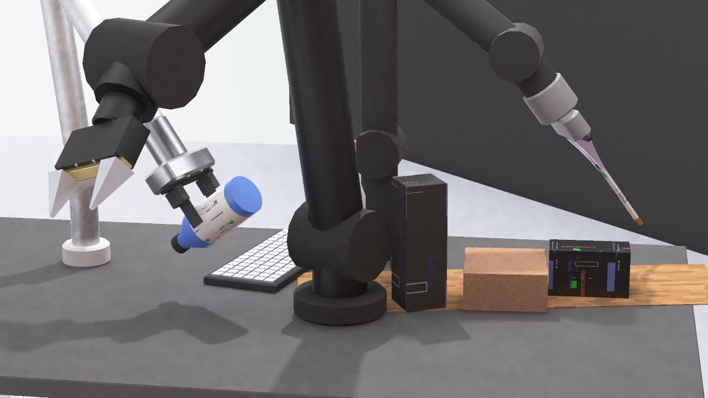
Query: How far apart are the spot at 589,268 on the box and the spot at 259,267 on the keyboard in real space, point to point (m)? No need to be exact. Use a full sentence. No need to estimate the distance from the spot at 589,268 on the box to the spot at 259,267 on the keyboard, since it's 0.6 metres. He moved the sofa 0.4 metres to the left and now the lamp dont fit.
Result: The spot at 589,268 on the box and the spot at 259,267 on the keyboard are 0.6 metres apart.
